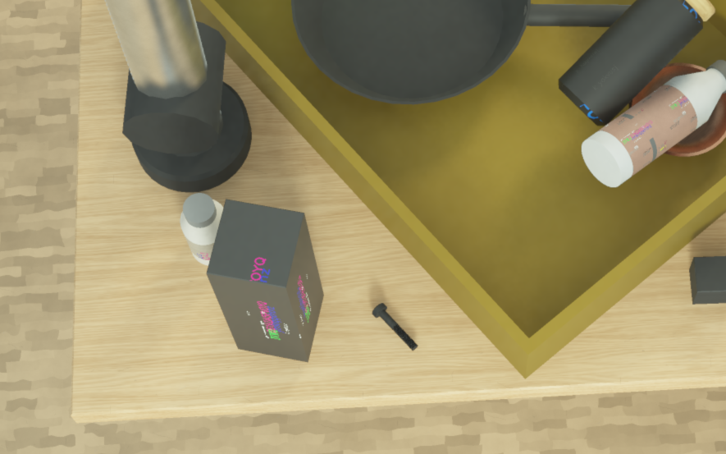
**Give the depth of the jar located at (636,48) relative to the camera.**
1.52 meters

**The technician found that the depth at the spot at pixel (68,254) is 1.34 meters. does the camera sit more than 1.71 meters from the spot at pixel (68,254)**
no

